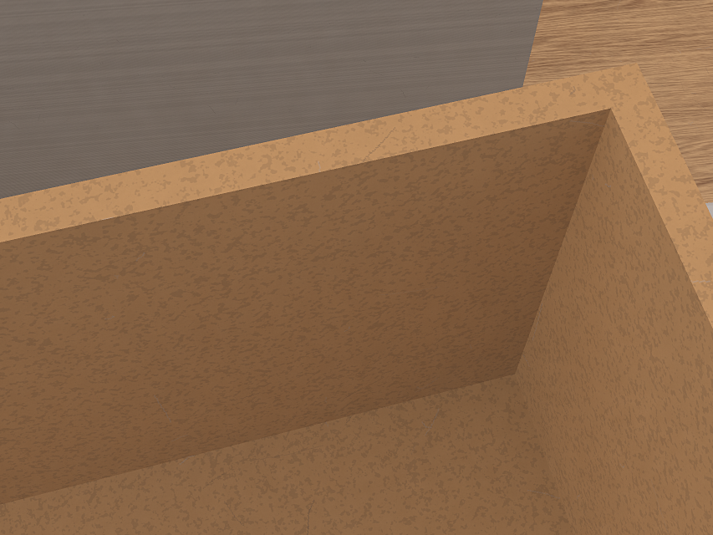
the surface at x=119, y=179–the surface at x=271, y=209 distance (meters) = 0.026
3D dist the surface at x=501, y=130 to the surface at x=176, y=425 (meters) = 0.116
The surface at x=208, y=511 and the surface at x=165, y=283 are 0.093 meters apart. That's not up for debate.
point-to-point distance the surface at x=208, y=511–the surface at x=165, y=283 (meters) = 0.093
